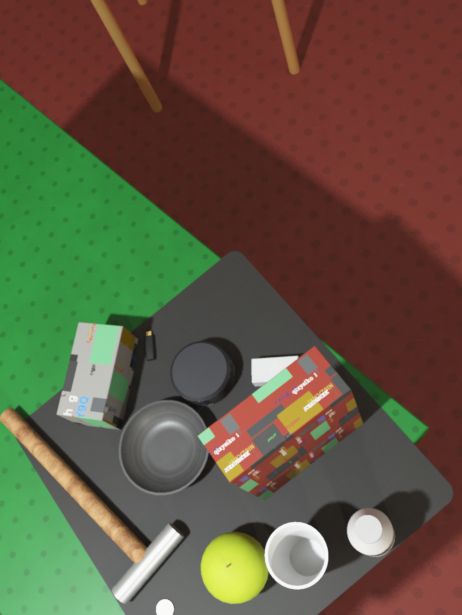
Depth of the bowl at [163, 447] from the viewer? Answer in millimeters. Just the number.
1017

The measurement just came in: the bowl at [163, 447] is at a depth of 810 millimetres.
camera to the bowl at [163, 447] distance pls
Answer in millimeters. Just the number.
810

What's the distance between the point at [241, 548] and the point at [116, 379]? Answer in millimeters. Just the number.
226

